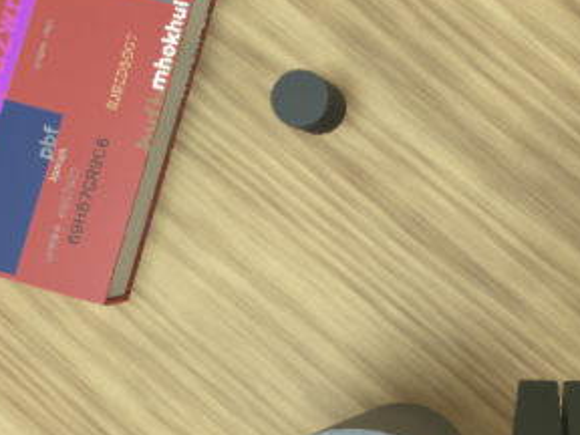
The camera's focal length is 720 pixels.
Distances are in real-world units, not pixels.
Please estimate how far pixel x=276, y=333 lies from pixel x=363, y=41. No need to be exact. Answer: 13cm
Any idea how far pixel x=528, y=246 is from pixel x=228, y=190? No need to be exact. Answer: 13cm
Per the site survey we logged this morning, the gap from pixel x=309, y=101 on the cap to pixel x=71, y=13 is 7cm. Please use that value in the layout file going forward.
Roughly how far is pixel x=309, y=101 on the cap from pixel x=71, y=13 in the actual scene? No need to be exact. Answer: 7cm
